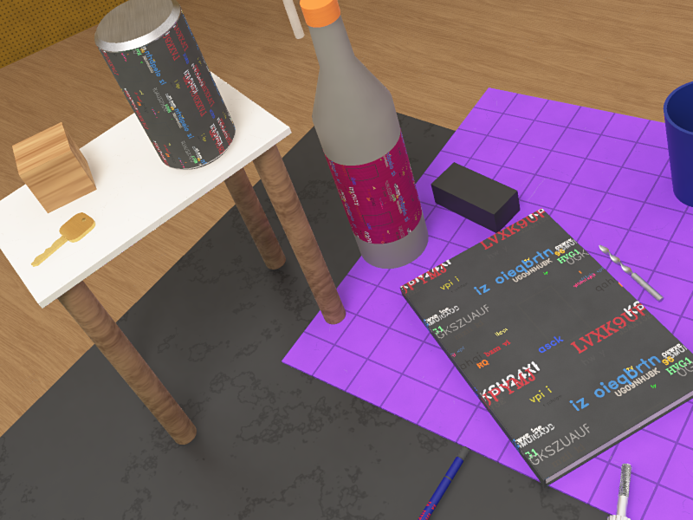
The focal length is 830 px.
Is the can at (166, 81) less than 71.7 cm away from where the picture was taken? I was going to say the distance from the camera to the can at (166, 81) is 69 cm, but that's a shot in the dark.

Yes

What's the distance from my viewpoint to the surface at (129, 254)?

Approx. 204.2 cm

